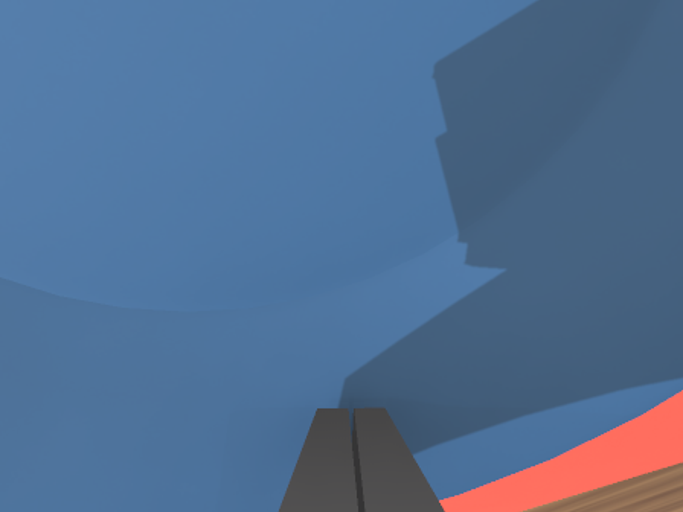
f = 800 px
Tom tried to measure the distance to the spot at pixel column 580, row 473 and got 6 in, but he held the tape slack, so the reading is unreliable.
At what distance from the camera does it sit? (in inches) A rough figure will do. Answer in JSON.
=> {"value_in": 8}
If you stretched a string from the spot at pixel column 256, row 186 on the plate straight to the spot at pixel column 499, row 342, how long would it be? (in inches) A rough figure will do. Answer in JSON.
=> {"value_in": 2}
